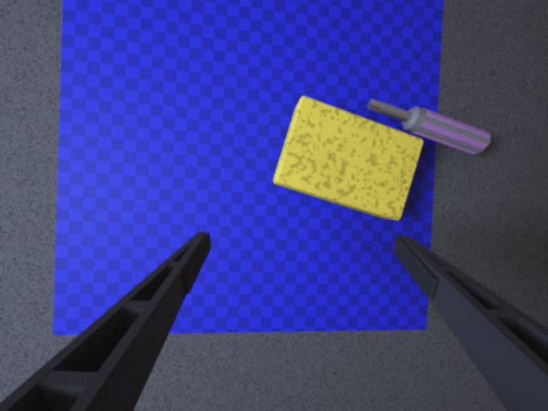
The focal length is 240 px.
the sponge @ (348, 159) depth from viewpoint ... 18.8 cm
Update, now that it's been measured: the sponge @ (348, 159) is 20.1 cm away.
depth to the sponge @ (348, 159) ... 20.1 cm
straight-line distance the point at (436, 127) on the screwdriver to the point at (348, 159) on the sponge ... 9.2 cm
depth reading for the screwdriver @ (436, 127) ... 21.9 cm
